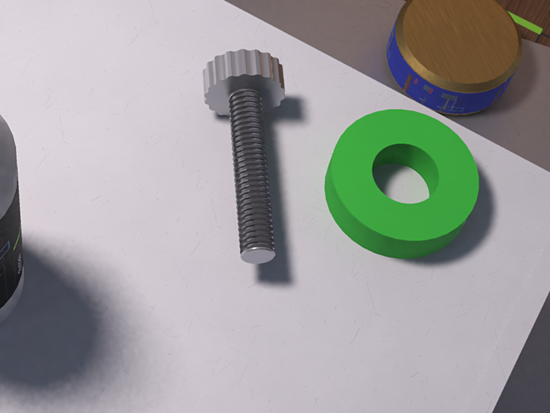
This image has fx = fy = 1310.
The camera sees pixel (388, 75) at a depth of 87 cm.
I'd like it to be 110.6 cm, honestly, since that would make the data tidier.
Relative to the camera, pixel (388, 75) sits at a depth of 87 cm.
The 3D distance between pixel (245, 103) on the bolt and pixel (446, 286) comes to 12.6 cm.
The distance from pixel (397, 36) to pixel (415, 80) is 3.1 cm.
